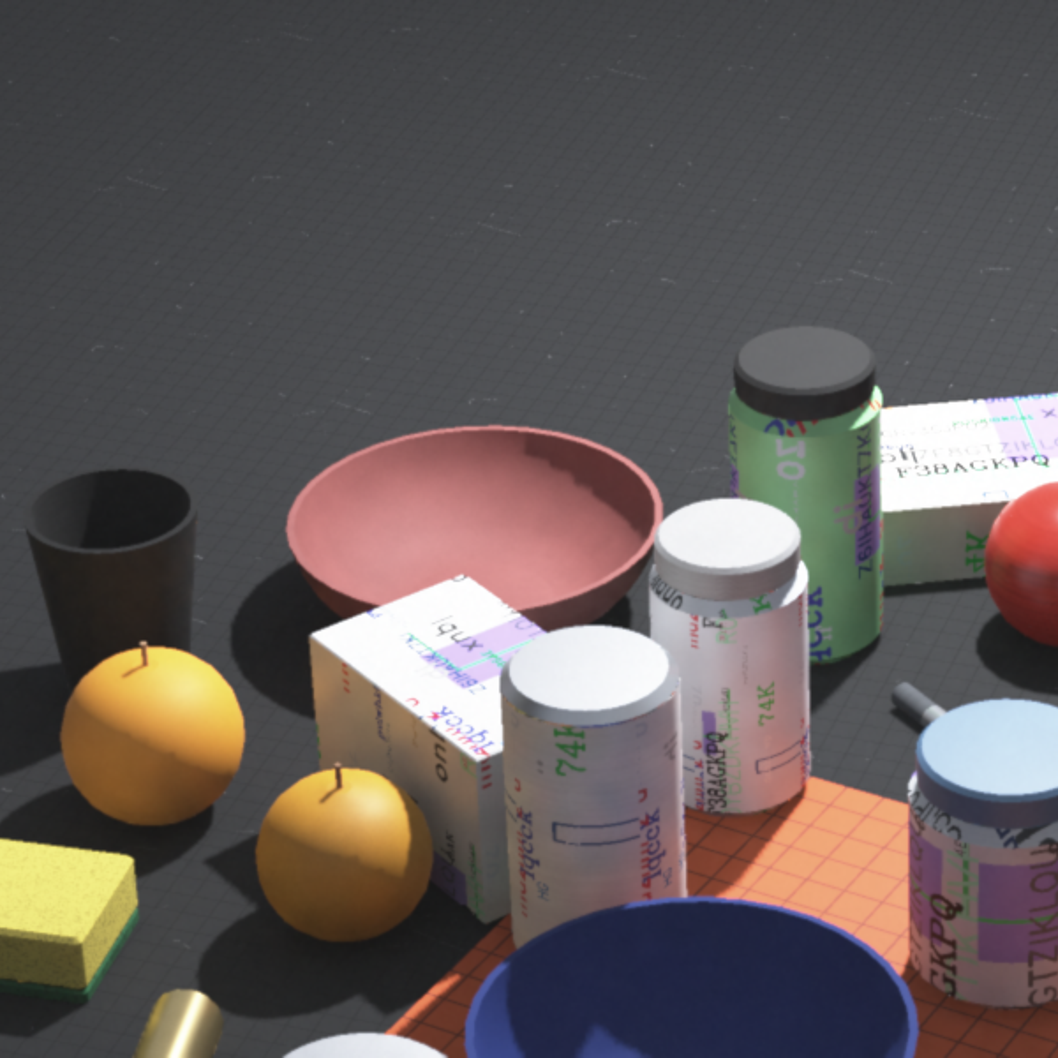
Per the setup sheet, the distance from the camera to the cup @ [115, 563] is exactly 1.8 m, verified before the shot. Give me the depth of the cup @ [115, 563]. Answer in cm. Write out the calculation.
Distance = 180.0 cm (from the question)
Answer: 180.0 cm
